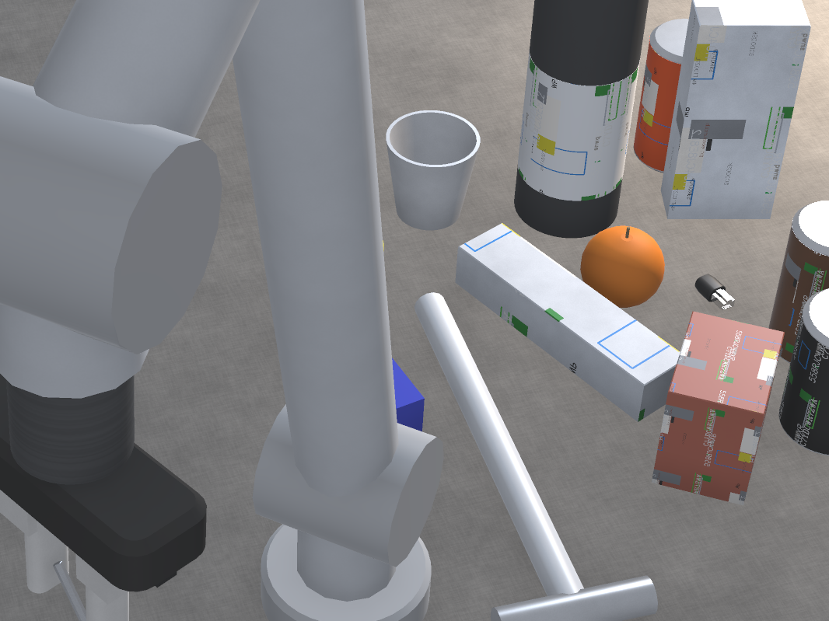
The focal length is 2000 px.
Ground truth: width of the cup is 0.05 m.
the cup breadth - 0.05 m
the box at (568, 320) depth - 1.12 m
